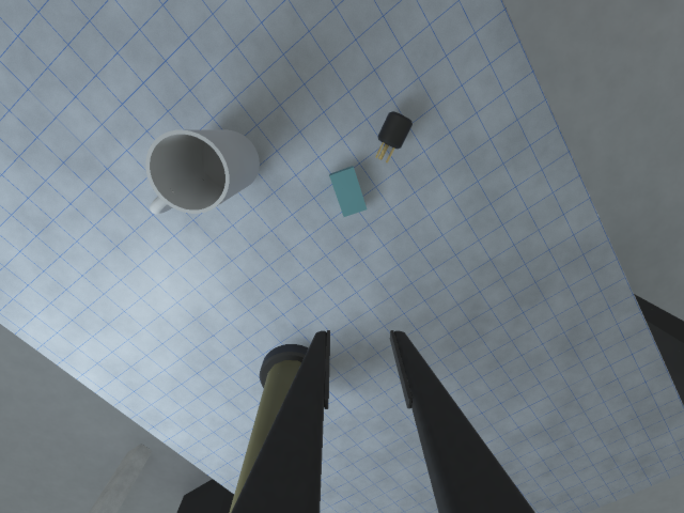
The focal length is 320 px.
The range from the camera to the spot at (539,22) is 1.006 m.
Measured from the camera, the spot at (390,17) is 0.311 m away.
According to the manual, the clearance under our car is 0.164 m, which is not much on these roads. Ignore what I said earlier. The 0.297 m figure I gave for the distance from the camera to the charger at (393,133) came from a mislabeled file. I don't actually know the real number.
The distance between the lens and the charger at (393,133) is 0.323 m.
